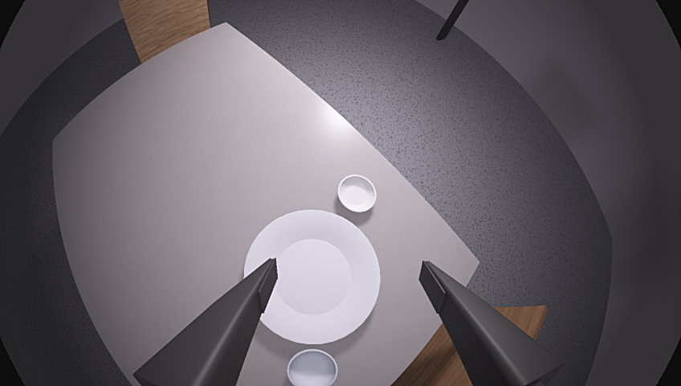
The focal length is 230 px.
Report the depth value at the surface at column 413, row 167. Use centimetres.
153.5
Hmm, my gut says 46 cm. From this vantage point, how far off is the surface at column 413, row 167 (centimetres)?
153.5
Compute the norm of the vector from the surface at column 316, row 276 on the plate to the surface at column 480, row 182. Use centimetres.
175.1
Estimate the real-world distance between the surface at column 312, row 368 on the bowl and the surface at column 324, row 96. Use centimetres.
163.6
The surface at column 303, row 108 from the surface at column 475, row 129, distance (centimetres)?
199.7
